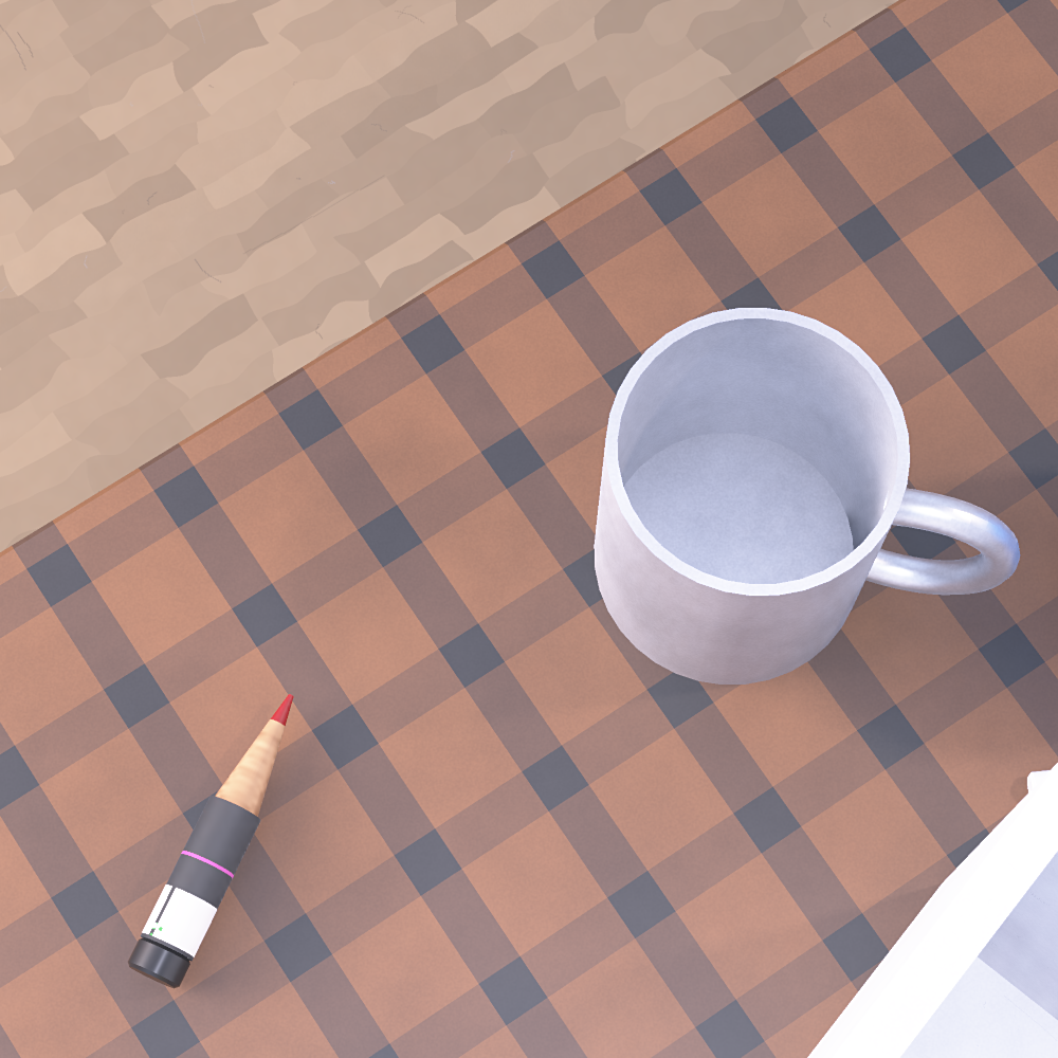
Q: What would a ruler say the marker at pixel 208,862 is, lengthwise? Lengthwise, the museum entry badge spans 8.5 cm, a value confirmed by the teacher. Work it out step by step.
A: Depth ≈ 73.0 cm
Edge pixels: (151, 977), (291, 695)
Size in the image = √((291 - 151)² + (977 - 695)²) = 315 px
Focal length ≈ 2640 px
Physical size = depth × size in the image / focal length = 73.0 × 315 / 2640 = 8.7 cm
